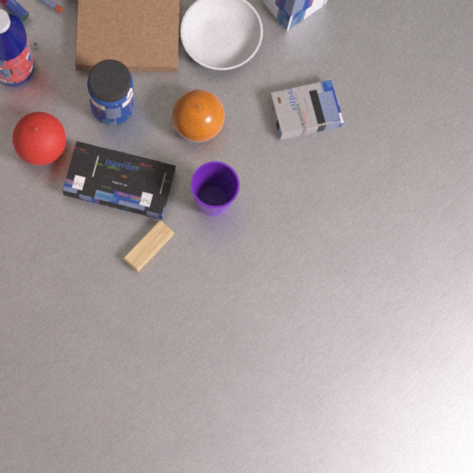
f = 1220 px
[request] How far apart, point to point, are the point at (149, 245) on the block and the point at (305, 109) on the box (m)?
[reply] Around 0.3 metres.
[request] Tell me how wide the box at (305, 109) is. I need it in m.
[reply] It's about 0.1 metres across.
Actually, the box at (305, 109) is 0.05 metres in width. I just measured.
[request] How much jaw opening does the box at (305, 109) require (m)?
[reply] 0.05 metres
